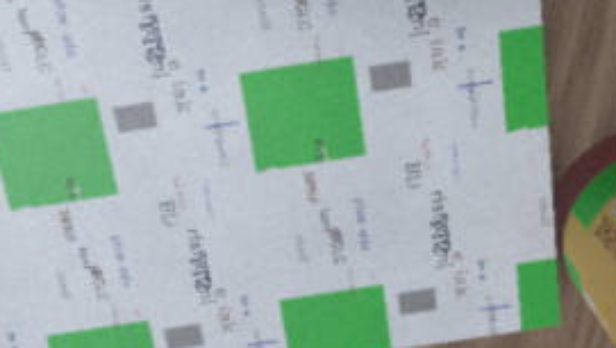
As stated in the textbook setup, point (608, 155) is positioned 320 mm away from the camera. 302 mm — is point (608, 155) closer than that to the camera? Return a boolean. false
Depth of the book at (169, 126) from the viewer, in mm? Depth: 302 mm.
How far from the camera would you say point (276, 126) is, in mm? 304 mm.
